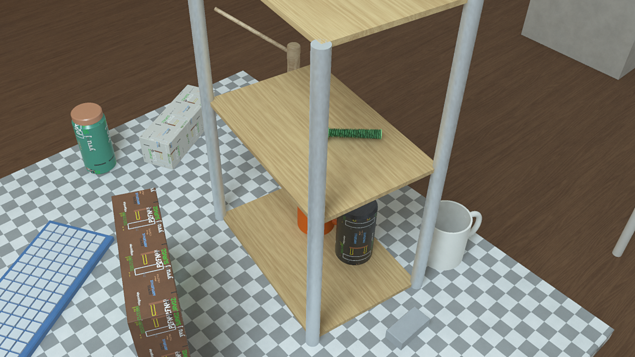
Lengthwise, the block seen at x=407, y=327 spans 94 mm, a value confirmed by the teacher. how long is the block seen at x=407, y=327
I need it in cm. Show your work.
Real size ≈ 9.4 cm (given)
Answer: 9.4 cm
